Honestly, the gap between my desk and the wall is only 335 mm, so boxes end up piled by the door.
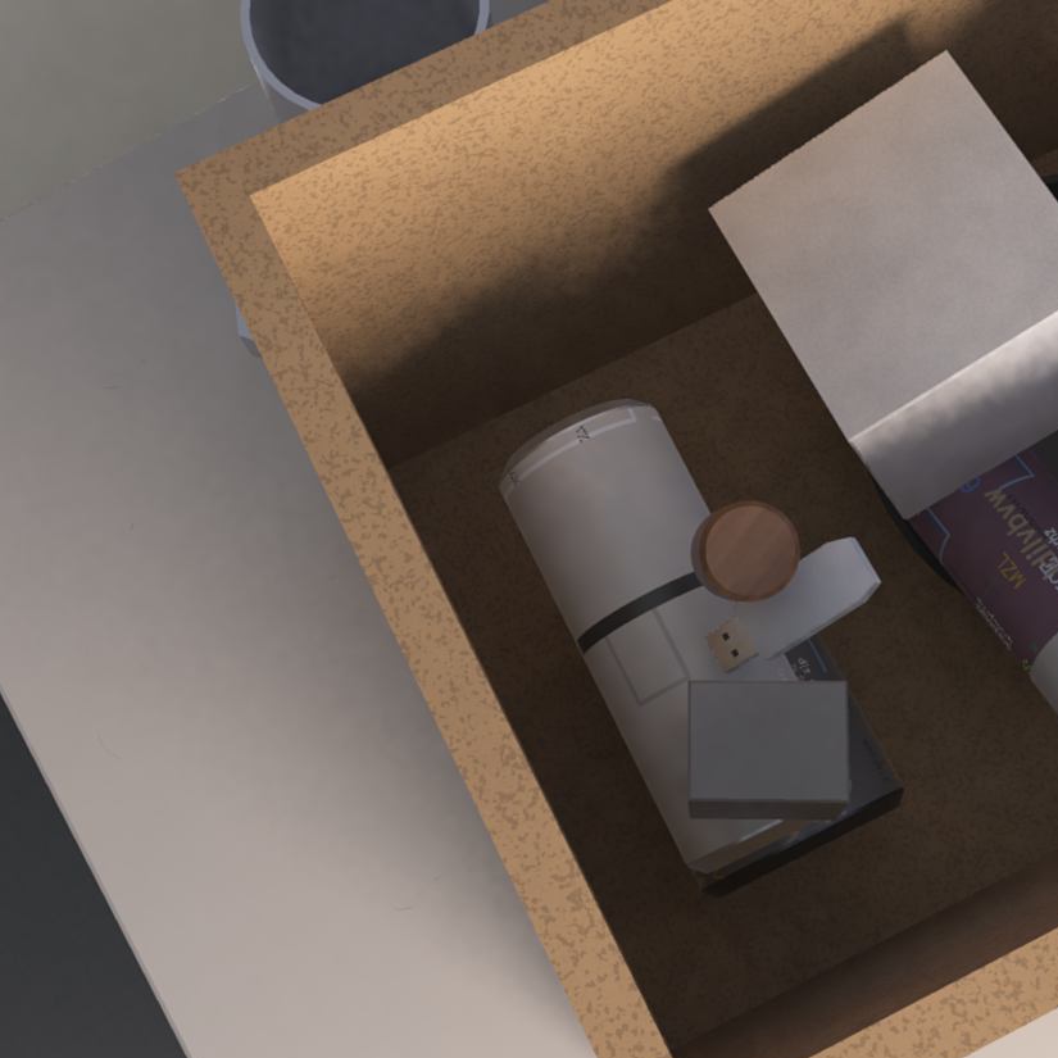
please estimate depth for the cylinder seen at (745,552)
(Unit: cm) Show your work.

Actual span ~ 2.7 cm
Opposite edges: (691, 550), (799, 550)
Span in the image = 799 - 691 = 108 px
Focal length ~ 1550 px
Distance = focal length * actual span / span in the image = 1550 * 2.7 / 108 = 38.8 cm
